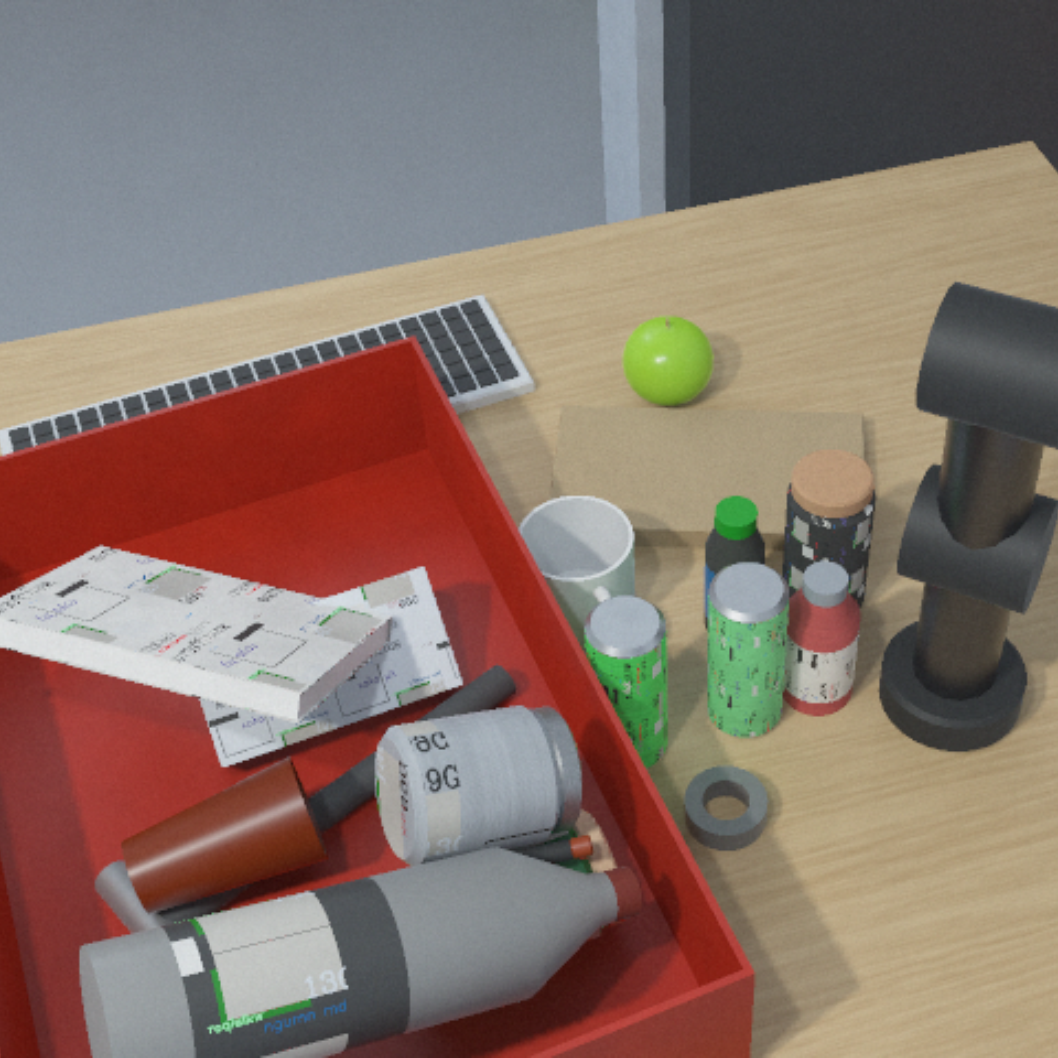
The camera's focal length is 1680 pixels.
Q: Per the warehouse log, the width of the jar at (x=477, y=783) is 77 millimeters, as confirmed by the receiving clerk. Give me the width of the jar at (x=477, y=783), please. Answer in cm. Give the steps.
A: True size ≈ 7.7 cm, as given
Answer: 7.7 cm
